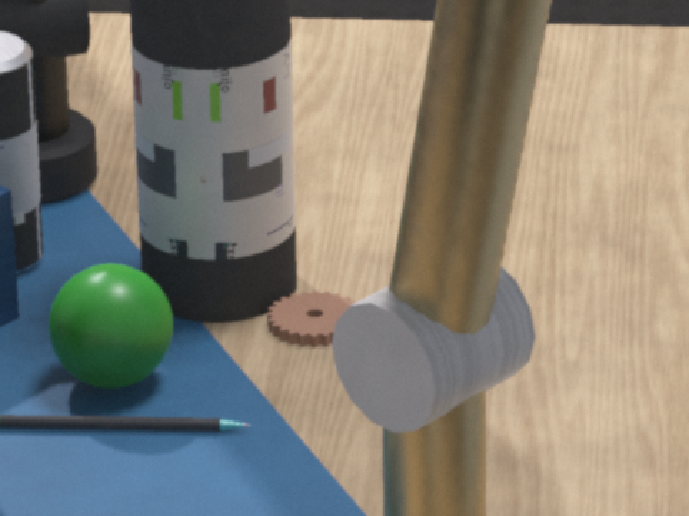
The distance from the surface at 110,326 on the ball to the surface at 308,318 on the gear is 0.14 m.
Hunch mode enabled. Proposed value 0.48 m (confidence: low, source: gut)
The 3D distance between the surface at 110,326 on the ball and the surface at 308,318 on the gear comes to 0.14 m.
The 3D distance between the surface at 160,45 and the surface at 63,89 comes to 0.2 m.
